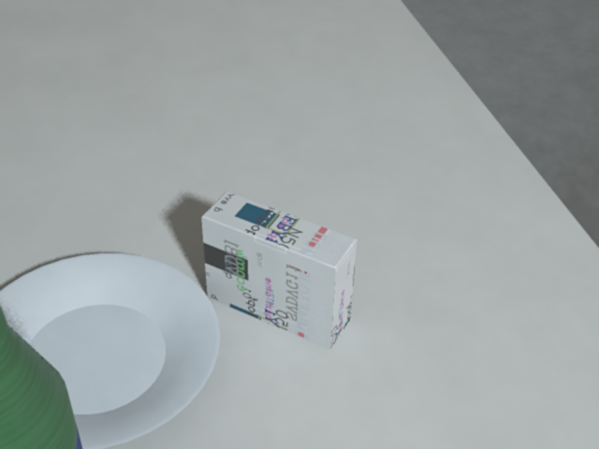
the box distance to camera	51.7 centimeters
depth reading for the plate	53.9 centimeters
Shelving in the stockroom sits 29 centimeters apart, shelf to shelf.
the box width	9.7 centimeters
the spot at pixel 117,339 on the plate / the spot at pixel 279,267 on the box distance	11.2 centimeters
